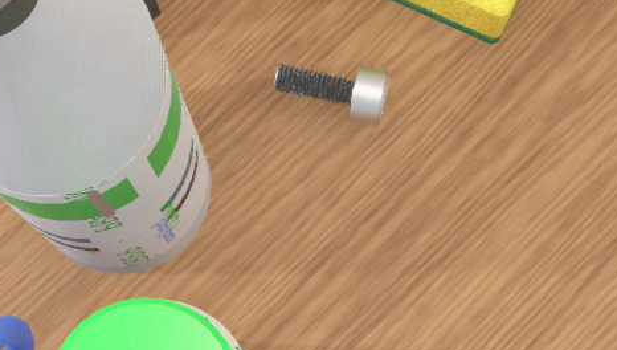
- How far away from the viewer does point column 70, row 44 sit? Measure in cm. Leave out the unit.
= 33.4
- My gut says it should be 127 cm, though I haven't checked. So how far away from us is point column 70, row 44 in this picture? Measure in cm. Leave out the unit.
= 33.4
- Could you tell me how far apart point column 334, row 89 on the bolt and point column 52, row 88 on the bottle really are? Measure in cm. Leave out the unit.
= 18.6
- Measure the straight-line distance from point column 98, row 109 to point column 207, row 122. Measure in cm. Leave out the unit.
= 17.1
